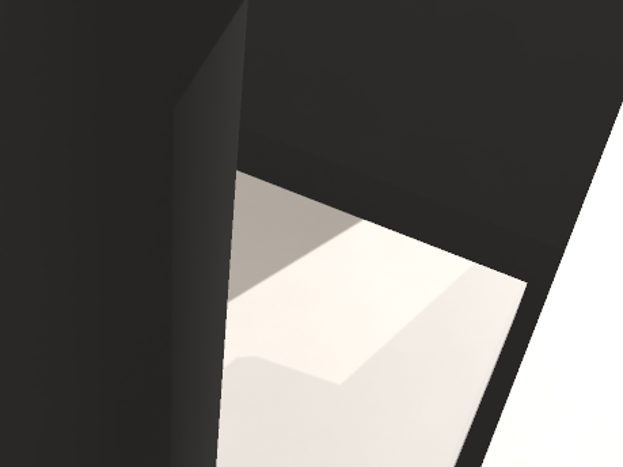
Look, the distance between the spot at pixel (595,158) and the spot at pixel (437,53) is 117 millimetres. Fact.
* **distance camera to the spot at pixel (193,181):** 202 millimetres
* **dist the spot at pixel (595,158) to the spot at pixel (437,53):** 117 millimetres
